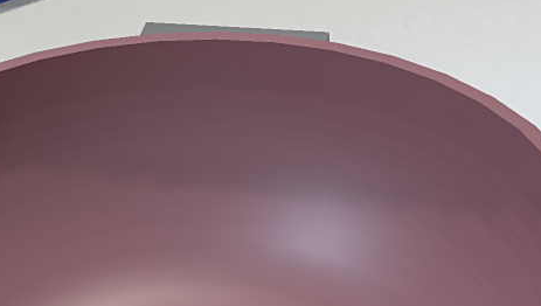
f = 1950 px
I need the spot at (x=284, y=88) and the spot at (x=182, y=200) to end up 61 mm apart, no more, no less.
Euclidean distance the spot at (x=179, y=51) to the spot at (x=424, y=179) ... 50 mm
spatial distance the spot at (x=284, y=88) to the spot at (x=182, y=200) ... 28 mm
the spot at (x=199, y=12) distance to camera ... 451 mm
